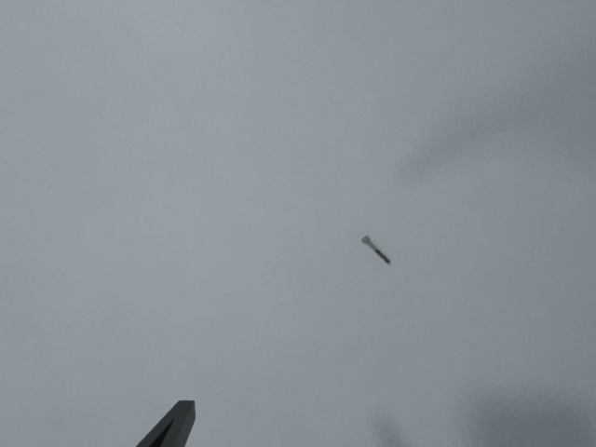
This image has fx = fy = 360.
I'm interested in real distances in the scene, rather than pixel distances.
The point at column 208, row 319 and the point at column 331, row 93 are 0.19 m apart.
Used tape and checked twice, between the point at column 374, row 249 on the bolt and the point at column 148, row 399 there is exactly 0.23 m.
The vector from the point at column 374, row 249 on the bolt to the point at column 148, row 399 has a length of 0.23 m.
